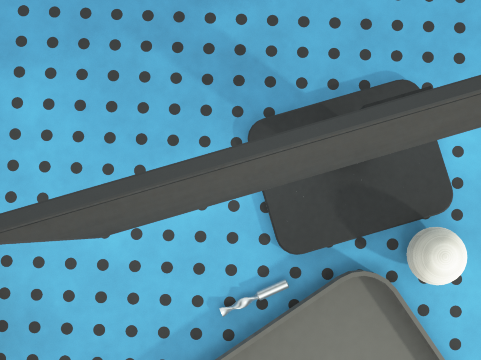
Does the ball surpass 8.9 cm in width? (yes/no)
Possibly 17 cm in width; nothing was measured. No.
